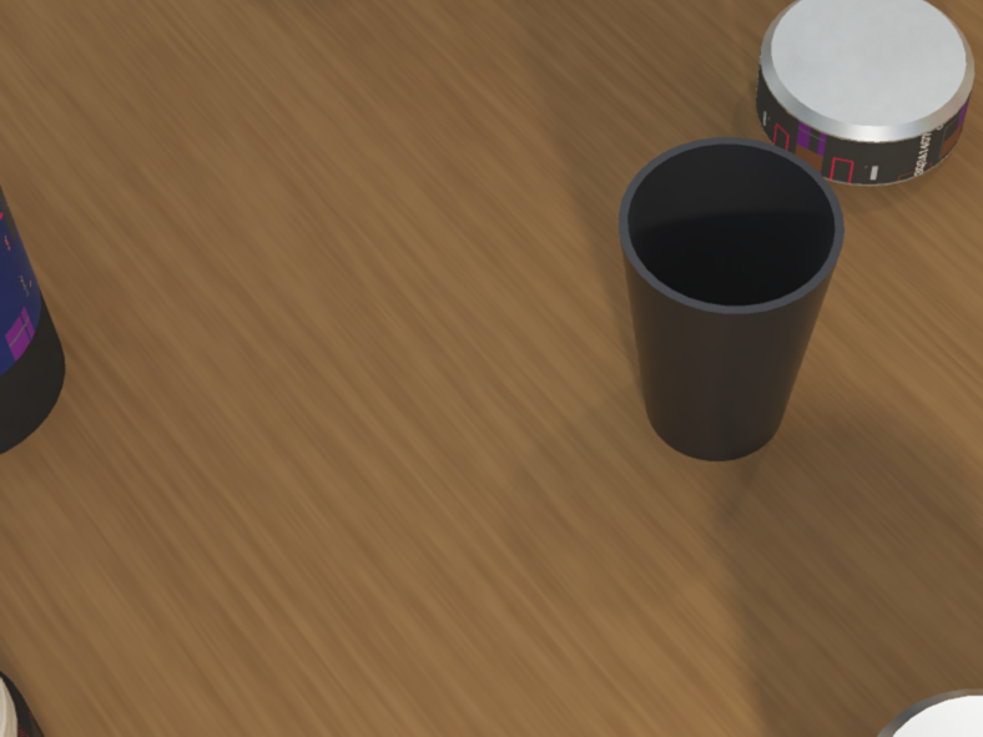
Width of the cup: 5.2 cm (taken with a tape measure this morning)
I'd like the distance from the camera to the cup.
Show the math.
Actual size = 5.2 cm (given)
Edges: (624, 263), (813, 329)
Apparent size = √((813 - 624)² + (329 - 263)²) = 200 px
Focal length ≈ 1930 px
Depth = focal length · actual size / apparent size = 1930 · 5.2 / 200 = 50.2 cm
